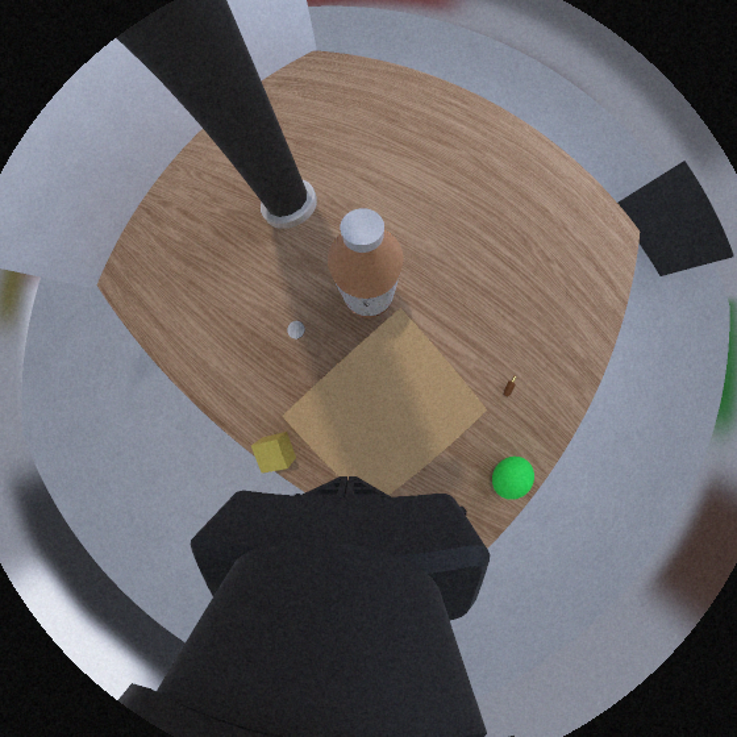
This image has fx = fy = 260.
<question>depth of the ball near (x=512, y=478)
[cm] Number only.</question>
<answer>29.7</answer>
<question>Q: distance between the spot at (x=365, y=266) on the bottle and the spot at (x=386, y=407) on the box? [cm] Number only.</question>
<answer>18.8</answer>
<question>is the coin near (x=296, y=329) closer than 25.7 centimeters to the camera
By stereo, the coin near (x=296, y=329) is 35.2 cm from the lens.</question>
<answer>no</answer>
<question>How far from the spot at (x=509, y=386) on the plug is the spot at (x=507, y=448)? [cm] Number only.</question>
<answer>10.1</answer>
